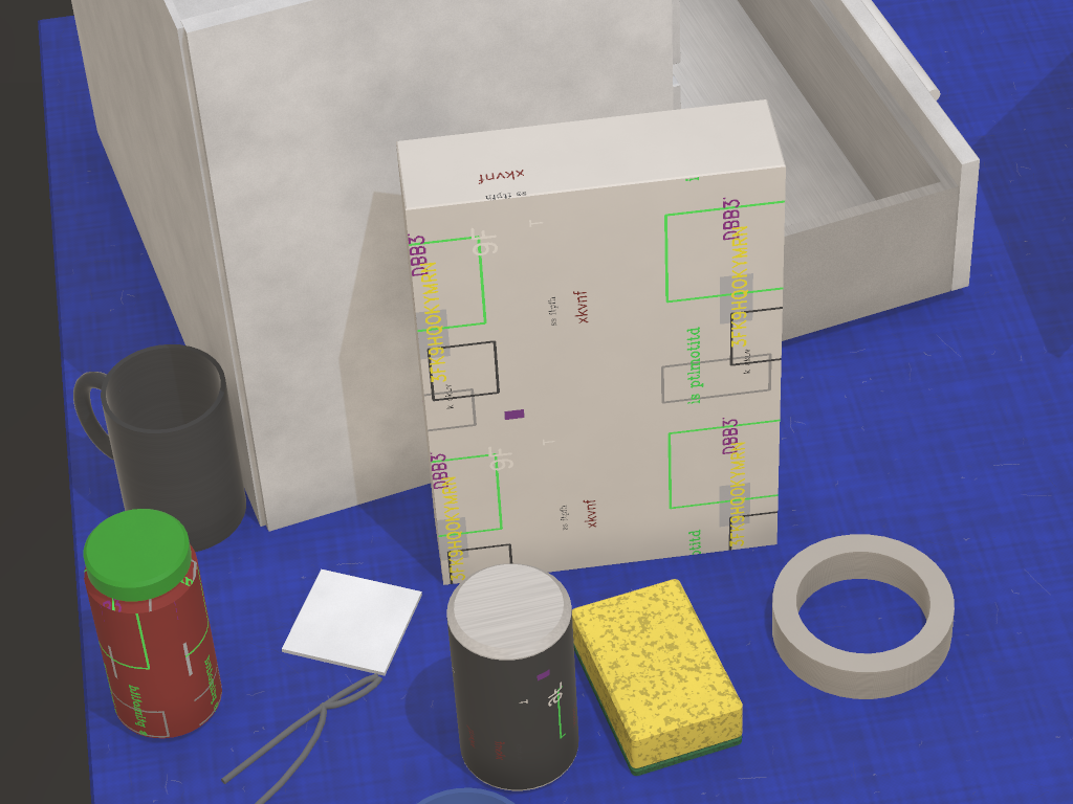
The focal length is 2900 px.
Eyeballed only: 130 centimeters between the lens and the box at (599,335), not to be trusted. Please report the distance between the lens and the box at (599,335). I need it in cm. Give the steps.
True size: about 19.9 cm
Edges: (418, 362), (780, 322)
Size in pixels = sqrt((780 - 418)^2 + (362 - 322)^2) = 364 px
Depth = focal length * true size / size in pixels = 2900 * 19.9 / 364 = 158.5 cm
